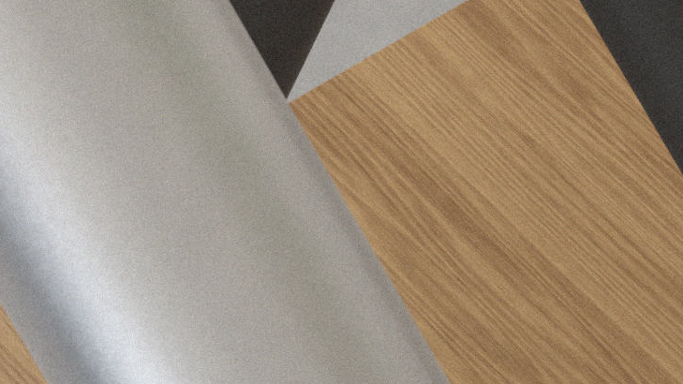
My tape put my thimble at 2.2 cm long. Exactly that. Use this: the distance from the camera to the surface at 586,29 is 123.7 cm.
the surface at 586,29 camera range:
123.7 cm
